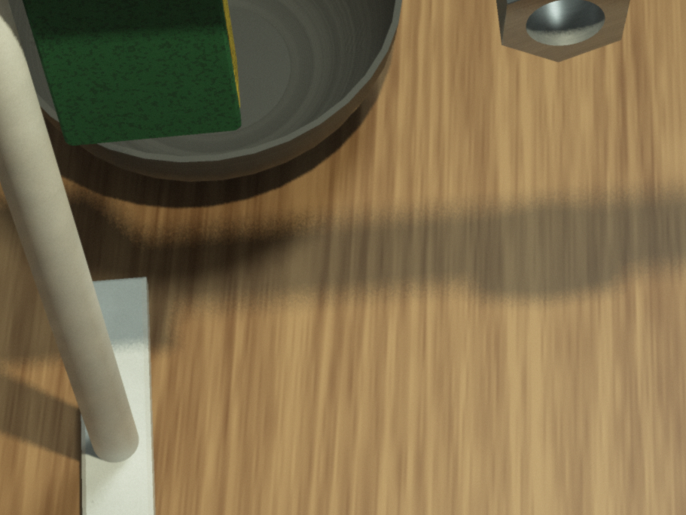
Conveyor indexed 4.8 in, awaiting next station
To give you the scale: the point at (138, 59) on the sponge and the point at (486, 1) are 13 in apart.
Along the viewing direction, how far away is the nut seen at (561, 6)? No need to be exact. The depth is 22 in.
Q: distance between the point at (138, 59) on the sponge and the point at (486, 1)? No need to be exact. I get 13 in.
